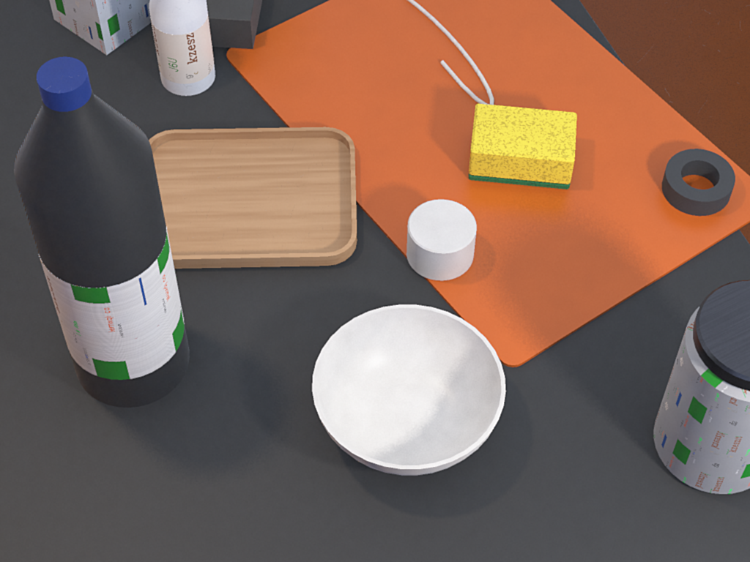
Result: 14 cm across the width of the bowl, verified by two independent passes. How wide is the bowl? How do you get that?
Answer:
Physical span ≈ 14.0 cm, as given
Answer: 14.0 cm
